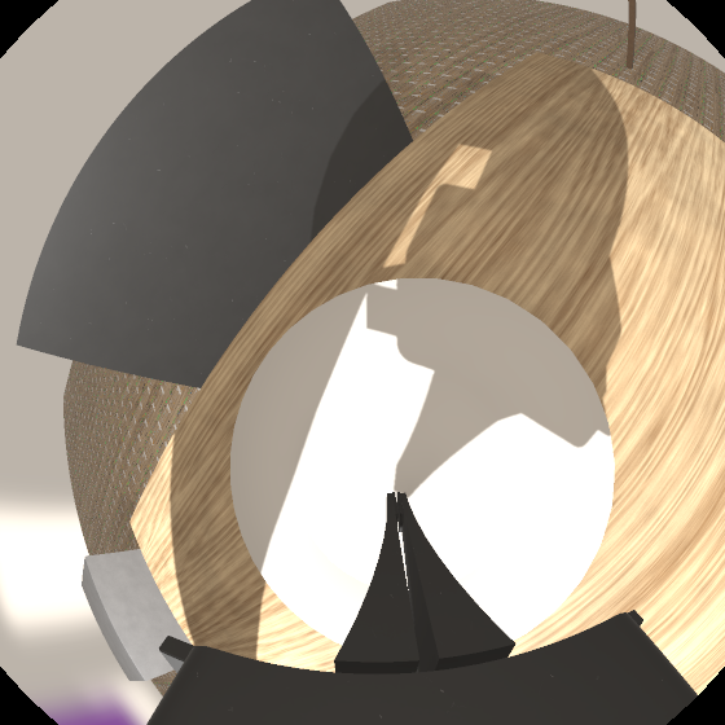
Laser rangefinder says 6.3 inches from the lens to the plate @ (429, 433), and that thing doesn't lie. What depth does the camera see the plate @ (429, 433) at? 6.3 inches
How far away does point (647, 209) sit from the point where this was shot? 4.7 inches
